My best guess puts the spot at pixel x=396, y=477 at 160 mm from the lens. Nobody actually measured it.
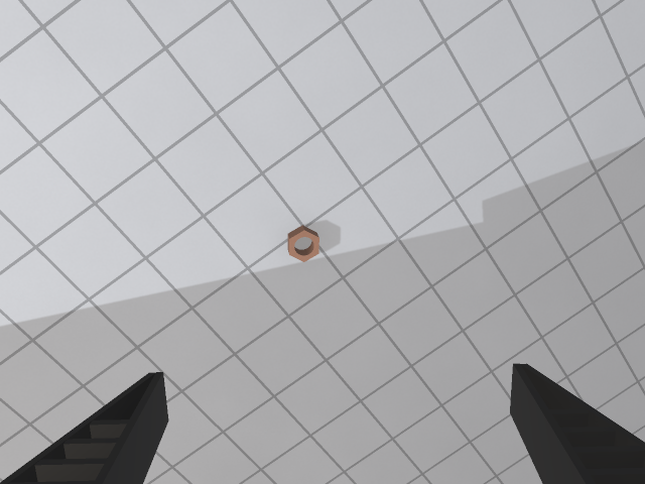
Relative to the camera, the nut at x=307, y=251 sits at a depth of 211 mm.
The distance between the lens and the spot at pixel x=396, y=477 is 255 mm.
